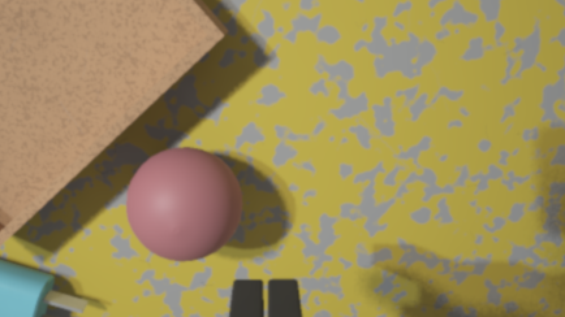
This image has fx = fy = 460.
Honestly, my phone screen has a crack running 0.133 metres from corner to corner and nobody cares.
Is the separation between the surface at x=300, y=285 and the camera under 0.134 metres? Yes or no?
No.
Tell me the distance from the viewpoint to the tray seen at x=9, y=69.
The depth is 0.159 metres.
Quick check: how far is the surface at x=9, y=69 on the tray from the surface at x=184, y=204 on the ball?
It's about 0.081 metres.
